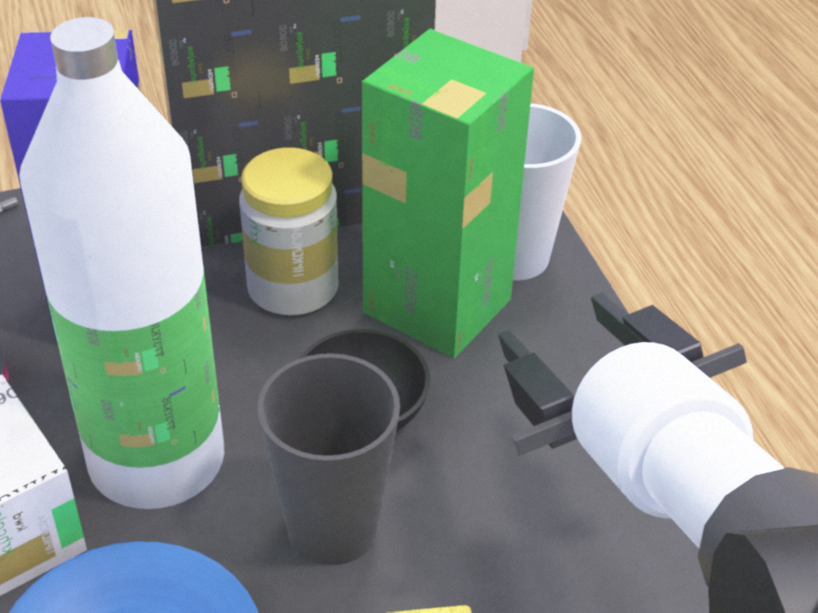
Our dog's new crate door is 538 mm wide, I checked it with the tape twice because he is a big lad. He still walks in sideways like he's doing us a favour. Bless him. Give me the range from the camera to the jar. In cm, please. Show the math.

True size ≈ 11.6 cm
Endpoints: (286, 147), (291, 314)
Size in pixels = √((291 − 286)² + (314 − 147)²) = 167 px
Focal length ≈ 1300 px
Distance = focal length × true size ÷ size in pixels = 1300 × 11.6 ÷ 167 = 90.3 cm
